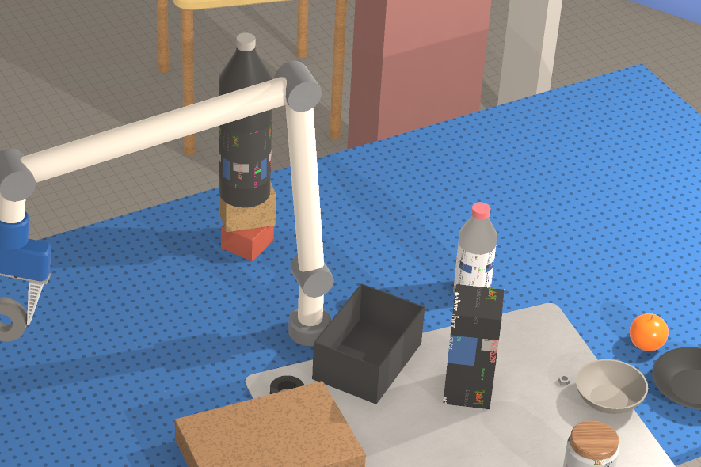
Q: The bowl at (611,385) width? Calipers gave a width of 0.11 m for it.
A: 0.11 m
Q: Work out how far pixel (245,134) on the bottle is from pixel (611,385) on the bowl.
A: 0.71 m
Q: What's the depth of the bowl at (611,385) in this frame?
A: 2.95 m
